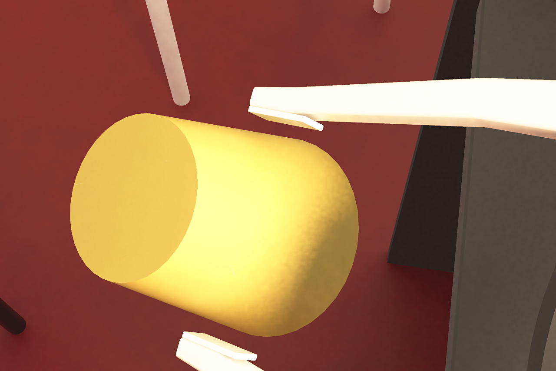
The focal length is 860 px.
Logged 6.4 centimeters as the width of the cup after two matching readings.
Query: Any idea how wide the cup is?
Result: 6.4 centimeters
